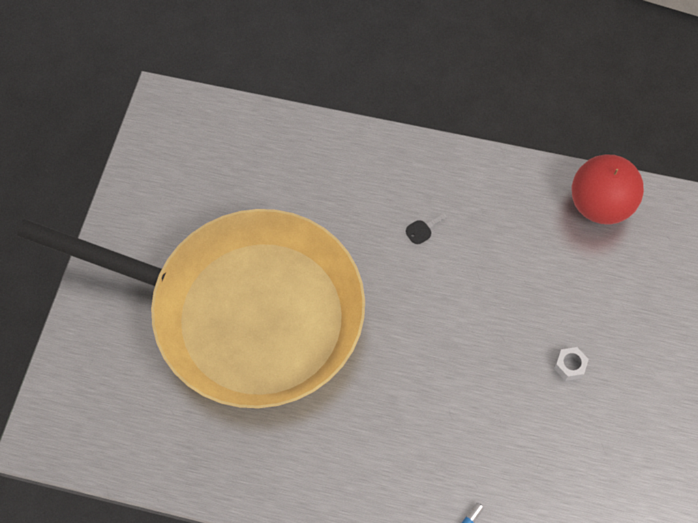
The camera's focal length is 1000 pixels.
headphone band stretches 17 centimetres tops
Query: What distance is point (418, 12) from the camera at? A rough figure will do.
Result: 212 centimetres
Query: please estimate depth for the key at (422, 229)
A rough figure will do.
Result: 121 centimetres
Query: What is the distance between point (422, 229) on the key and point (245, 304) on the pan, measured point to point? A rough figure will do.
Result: 23 centimetres
